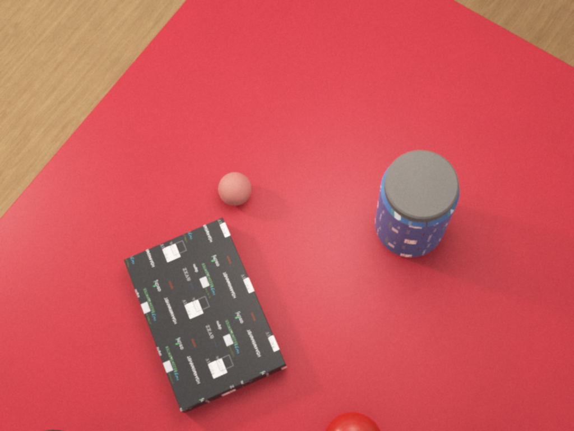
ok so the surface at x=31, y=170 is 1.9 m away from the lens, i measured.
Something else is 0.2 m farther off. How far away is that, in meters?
2.1 m
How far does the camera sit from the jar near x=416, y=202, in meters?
approximately 0.78 m
